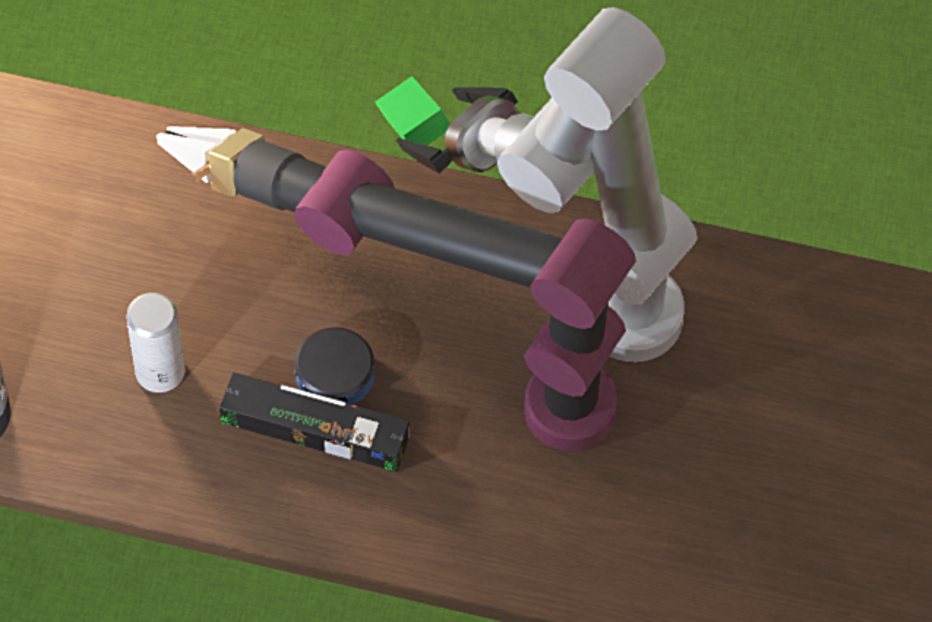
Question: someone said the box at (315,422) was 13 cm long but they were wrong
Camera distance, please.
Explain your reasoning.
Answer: Physical size ≈ 20.1 cm
Edges: (224, 396), (406, 447)
Size in pixels = √((406 - 224)² + (447 - 396)²) = 189 px
Focal length ≈ 3580 px
Distance = focal length × physical size / size in pixels = 3580 × 20.1 / 189 = 380.7 cm
